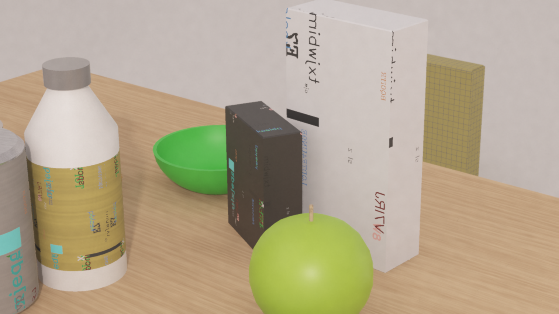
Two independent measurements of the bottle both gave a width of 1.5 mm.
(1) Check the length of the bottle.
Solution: About 154 mm
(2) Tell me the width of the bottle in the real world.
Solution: About 59 mm, going by the photo. Is 1.5 mm a typo?
